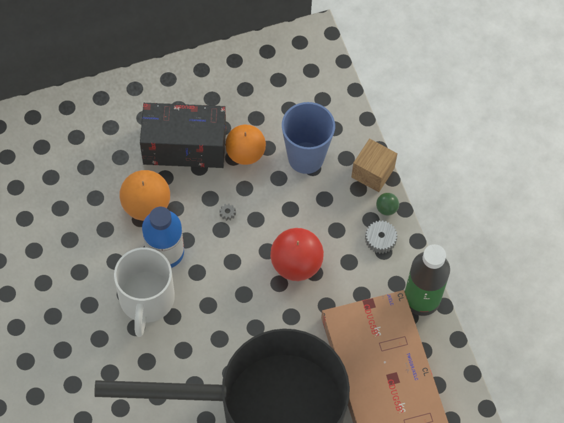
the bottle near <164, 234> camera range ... 2 m.
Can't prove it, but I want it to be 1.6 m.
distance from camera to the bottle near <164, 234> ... 2 m.
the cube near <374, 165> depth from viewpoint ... 2.1 m.
